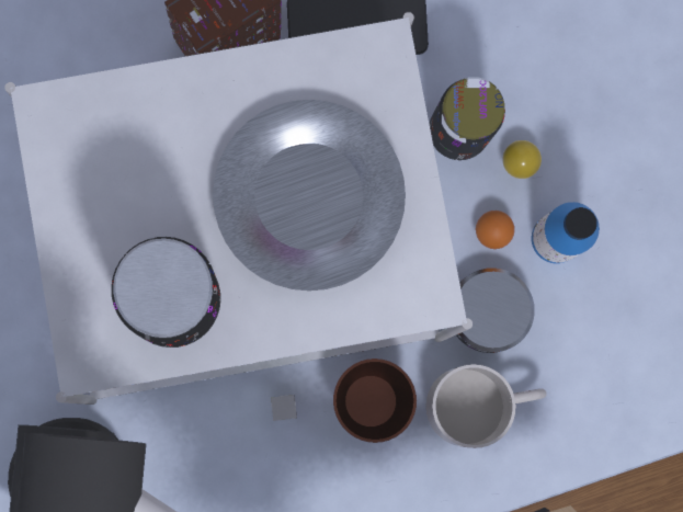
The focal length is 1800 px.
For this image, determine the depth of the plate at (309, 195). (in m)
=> The plate at (309, 195) sits 1.58 m from the camera.
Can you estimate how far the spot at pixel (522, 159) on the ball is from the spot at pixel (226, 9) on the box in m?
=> Between the spot at pixel (226, 9) on the box and the spot at pixel (522, 159) on the ball, the distance is 0.35 m.
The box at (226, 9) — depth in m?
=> The distance between the lens and the box at (226, 9) is 1.7 m.
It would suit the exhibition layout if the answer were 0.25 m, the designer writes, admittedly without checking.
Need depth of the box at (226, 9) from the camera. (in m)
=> In camera coordinates, the box at (226, 9) has a depth of 1.7 m.
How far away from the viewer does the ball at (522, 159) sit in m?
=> The z-distance from the camera to the ball at (522, 159) is 1.84 m.
